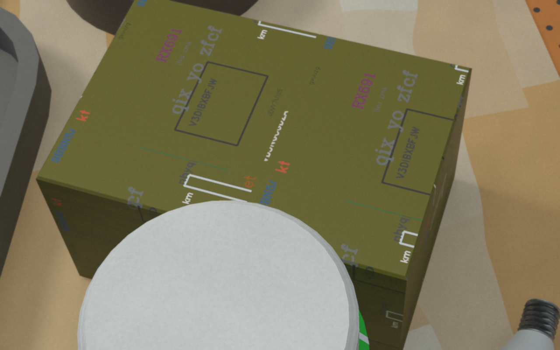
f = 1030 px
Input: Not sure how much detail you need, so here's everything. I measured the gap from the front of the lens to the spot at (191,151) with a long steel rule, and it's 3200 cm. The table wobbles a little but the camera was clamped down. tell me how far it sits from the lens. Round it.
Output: Roughly 31 cm. The 3200 cm figure must have the wrong number or unit.
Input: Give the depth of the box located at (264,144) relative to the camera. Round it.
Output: ~31 cm.
